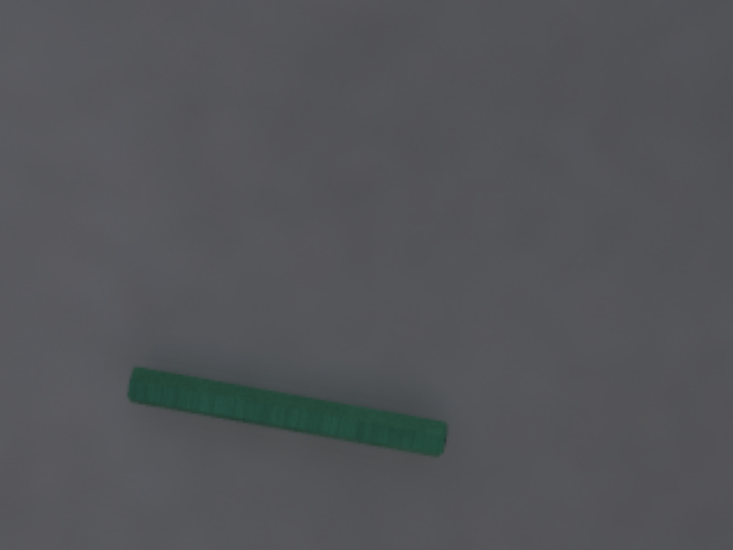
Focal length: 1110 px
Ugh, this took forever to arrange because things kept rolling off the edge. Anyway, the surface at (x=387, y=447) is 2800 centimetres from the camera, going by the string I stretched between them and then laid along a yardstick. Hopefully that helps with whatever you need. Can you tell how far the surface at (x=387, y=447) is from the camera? I think there's been a mix-up: it looks like 23.9 centimetres, not 2800 centimetres.
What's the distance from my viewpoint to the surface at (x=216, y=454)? Around 24.4 centimetres
